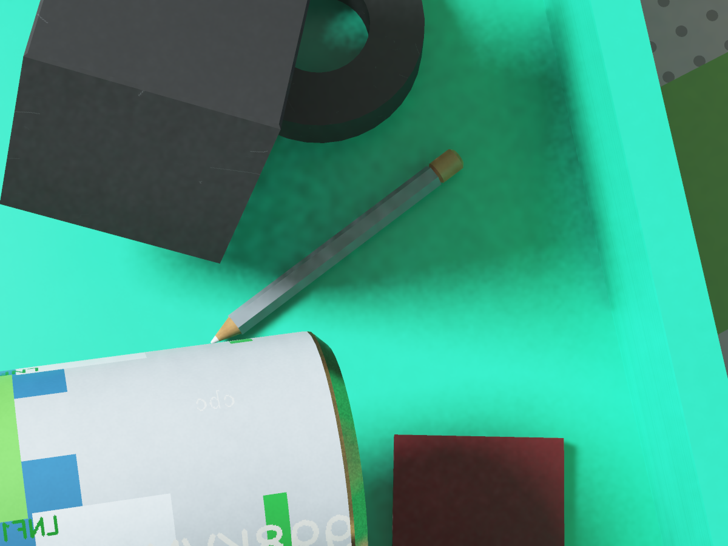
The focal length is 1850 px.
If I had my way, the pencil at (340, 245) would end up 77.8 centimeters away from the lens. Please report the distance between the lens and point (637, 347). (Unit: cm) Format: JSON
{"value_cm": 54.1}
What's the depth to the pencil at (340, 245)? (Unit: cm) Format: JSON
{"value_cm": 56.9}
